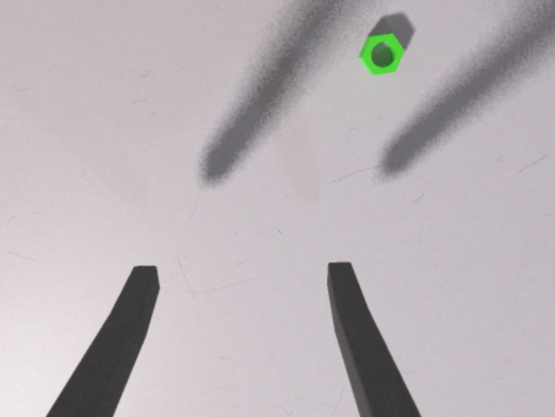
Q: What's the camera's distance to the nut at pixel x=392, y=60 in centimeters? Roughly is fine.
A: 18
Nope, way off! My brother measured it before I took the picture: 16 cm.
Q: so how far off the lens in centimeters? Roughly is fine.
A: 16
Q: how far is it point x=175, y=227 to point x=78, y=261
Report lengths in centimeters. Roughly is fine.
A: 4
